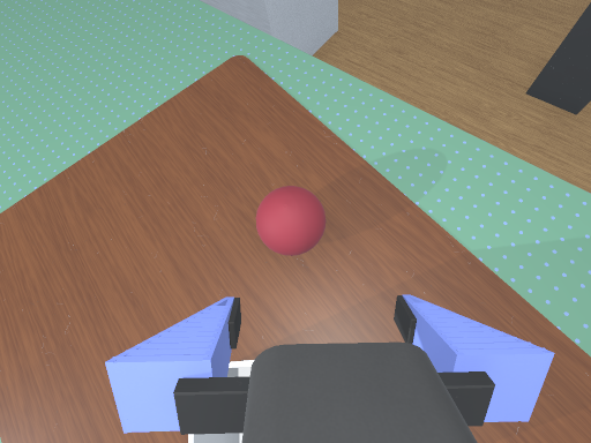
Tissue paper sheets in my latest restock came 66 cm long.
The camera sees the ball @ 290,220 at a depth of 23 cm.
